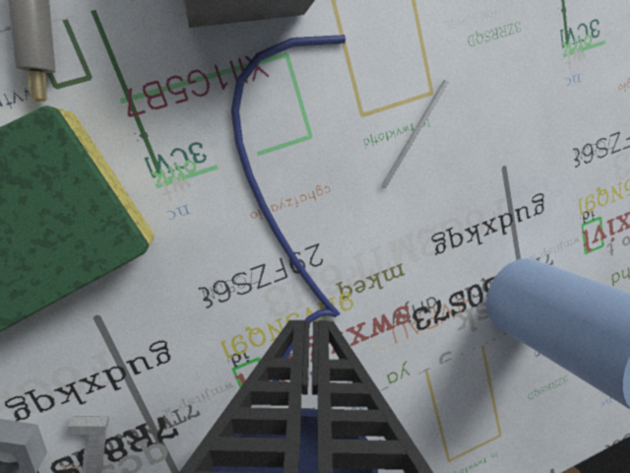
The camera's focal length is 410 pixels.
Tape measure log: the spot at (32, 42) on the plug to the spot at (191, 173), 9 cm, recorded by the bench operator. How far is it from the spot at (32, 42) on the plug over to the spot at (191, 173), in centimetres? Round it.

9 cm

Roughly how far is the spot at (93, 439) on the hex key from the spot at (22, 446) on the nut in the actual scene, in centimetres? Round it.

approx. 3 cm

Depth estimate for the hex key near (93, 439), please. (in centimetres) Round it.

approx. 24 cm

